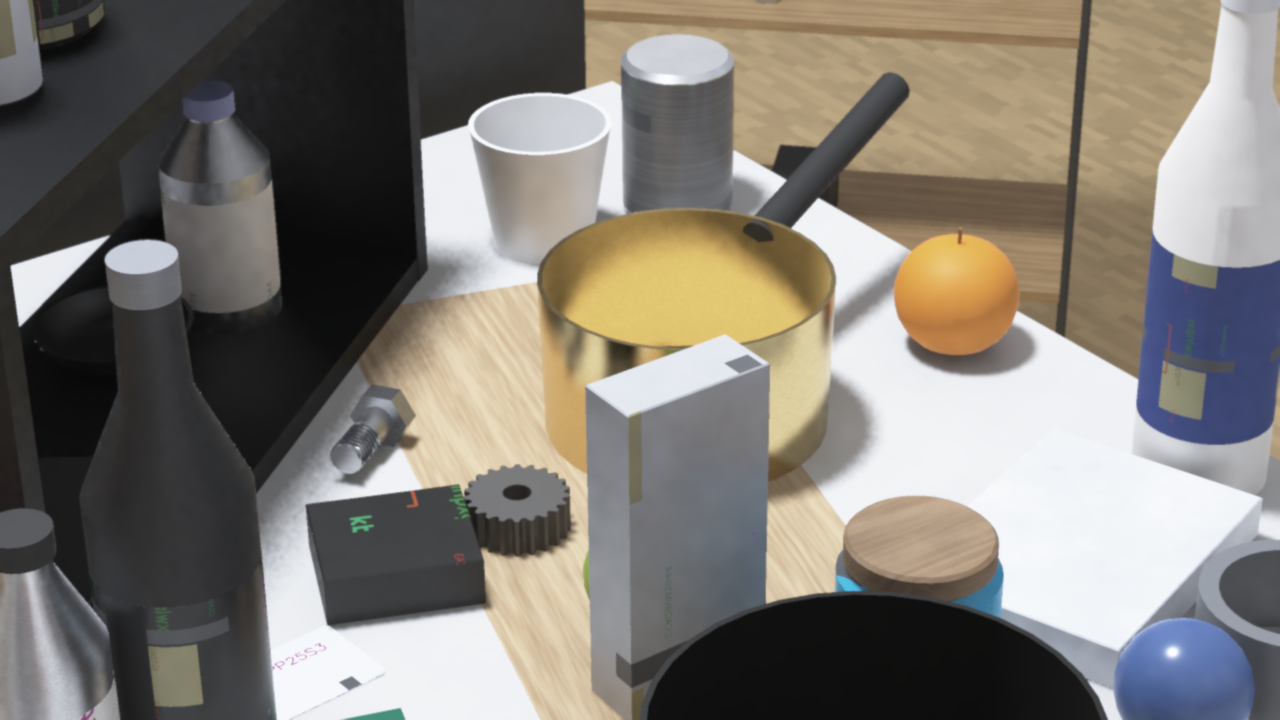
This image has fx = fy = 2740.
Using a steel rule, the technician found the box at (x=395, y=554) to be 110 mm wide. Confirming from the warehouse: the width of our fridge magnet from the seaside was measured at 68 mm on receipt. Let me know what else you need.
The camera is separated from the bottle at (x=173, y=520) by 1488 mm.
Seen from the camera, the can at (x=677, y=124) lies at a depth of 2260 mm.
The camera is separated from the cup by 2207 mm.
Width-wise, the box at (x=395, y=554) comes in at 110 mm.
